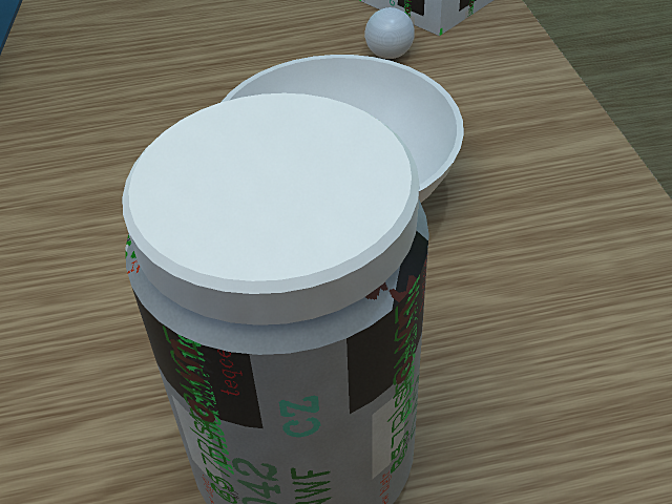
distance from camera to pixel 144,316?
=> 8.2 in
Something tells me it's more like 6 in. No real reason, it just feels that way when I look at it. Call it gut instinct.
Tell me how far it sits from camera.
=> 8.2 in
